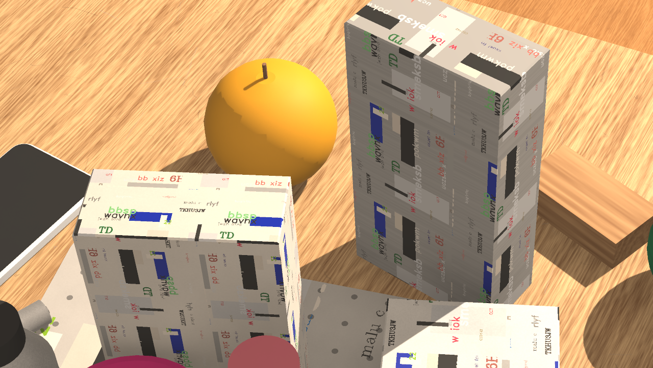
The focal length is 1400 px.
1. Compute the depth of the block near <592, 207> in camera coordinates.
Roughly 780 mm from the viewpoint.
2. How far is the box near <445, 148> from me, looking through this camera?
The depth is 679 mm.
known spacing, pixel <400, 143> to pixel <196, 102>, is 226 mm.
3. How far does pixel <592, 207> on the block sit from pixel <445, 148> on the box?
139 mm
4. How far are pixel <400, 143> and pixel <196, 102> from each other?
Straight line: 226 mm.
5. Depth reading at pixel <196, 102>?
That's 893 mm.
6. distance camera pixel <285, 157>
791 mm from the camera.
